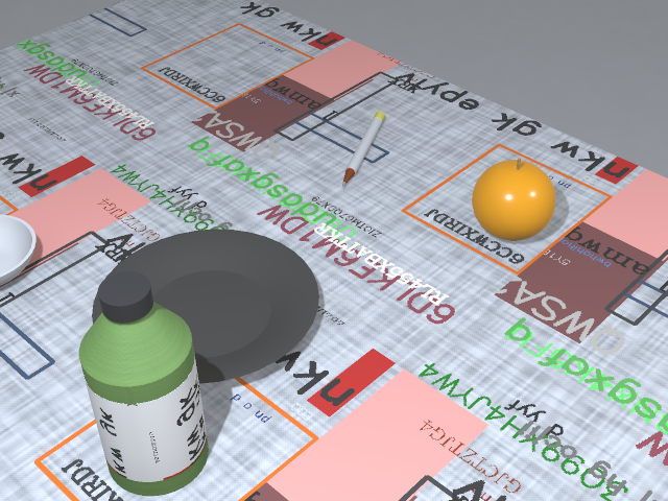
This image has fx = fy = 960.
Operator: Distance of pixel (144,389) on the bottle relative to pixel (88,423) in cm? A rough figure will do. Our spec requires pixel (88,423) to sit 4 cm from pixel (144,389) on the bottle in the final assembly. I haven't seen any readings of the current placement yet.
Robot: Straight-line distance, pixel (144,389) on the bottle to pixel (88,423): 13 cm.
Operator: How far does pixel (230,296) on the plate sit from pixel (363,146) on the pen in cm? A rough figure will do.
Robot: Going straight from pixel (363,146) on the pen to pixel (230,296) on the plate covers 23 cm.
